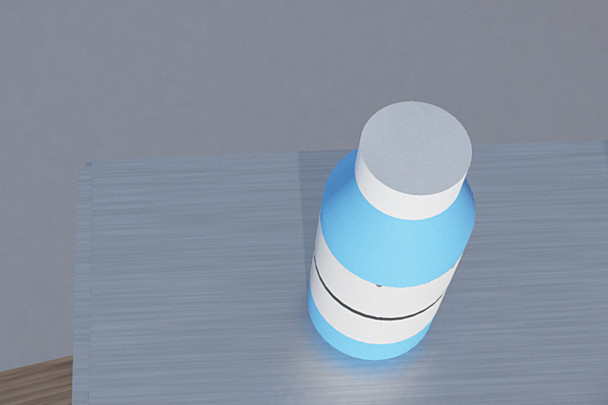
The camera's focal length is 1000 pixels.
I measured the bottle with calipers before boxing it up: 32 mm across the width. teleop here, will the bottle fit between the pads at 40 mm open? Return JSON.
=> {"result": true}
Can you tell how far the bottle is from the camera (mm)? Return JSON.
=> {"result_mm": 207}
